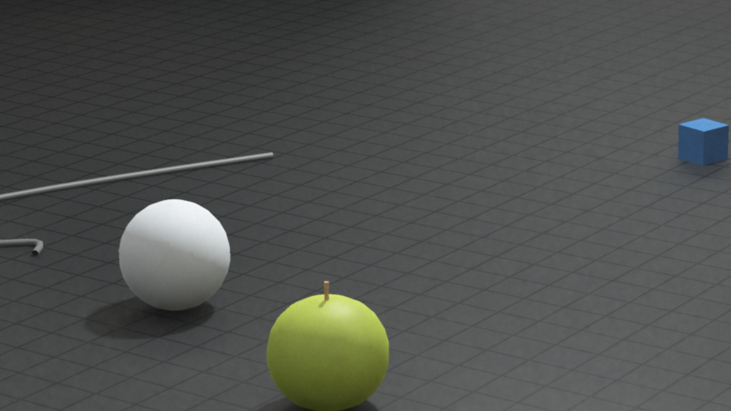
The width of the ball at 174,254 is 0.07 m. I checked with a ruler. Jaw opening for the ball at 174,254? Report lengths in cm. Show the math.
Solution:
Real size = 7.0 cm (given)
There's nothing to calculate: the width is 7.0 cm.
